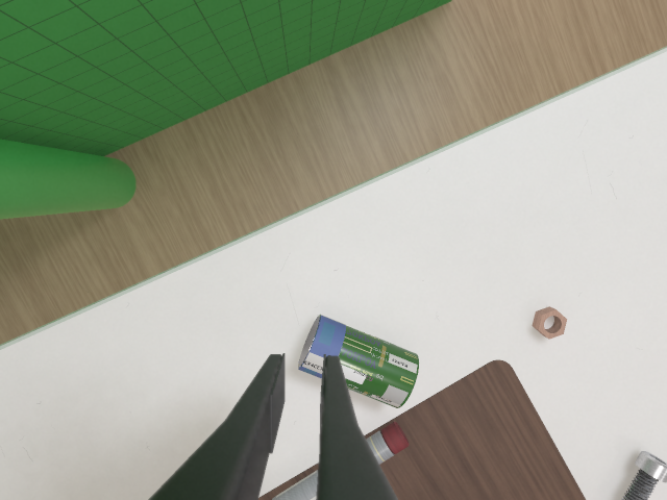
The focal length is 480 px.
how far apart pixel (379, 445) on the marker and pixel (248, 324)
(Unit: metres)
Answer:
0.105
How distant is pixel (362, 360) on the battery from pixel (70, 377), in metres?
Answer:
0.172
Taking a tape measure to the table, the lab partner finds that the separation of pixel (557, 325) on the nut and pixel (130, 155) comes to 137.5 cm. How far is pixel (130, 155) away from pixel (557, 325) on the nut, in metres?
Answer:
1.375
